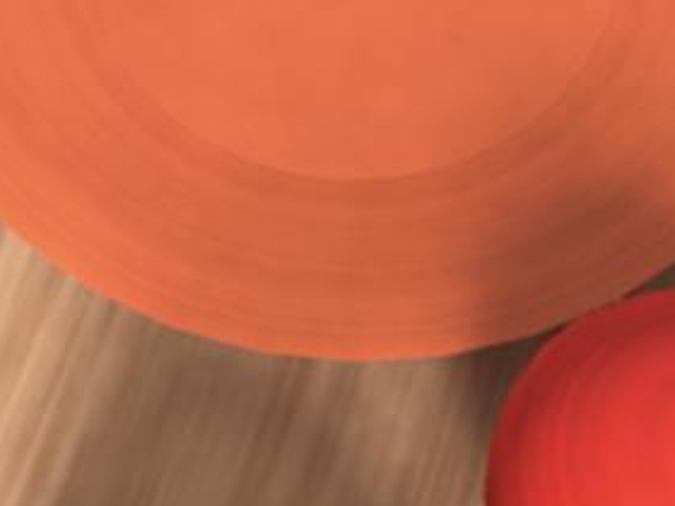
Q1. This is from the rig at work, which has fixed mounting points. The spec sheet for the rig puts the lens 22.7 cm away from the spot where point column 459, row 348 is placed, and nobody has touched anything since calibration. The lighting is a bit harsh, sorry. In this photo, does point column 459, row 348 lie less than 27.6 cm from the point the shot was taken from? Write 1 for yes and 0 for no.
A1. 1

